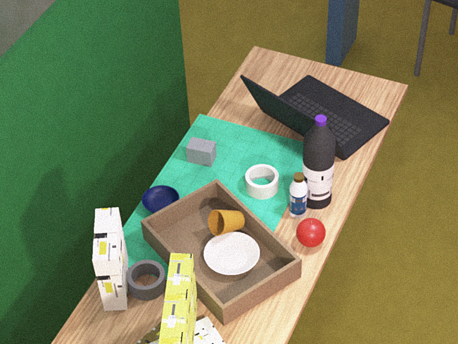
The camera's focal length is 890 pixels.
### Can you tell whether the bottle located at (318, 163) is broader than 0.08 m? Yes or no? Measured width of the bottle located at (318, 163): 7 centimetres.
no

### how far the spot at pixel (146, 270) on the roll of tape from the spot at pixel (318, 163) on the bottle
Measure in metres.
0.45 m

